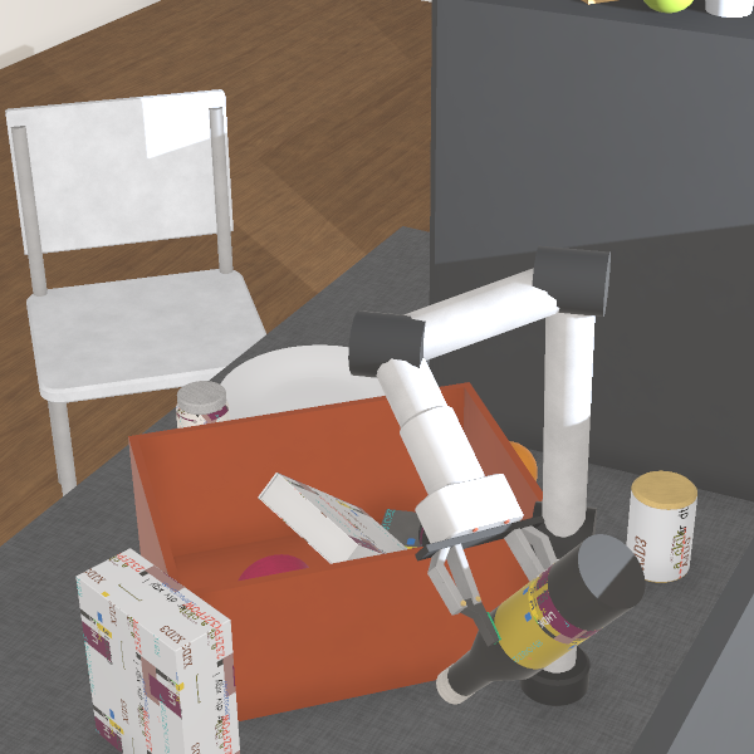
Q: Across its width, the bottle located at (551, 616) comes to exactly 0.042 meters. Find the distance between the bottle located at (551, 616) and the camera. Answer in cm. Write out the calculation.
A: Physical span ≈ 4.2 cm (from the question)
Edges: (514, 594), (561, 656)
Span in the image = √((561 - 514)² + (656 - 594)²) = 78 px
Focal length ≈ 1580 px
Depth = focal length · physical span / span in the image = 1580 · 4.2 / 78 = 85.1 cm
